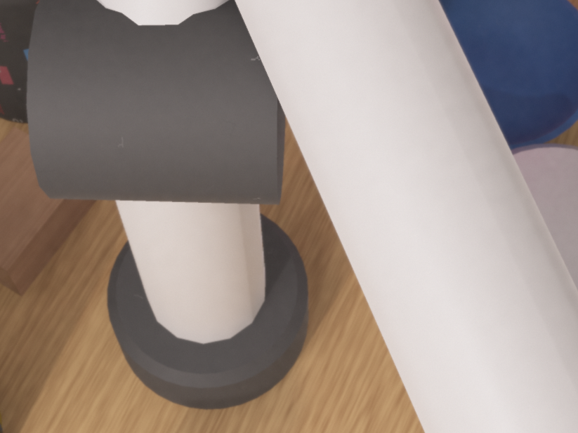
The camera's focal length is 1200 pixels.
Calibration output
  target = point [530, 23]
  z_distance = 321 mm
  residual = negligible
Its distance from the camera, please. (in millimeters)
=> 321 mm
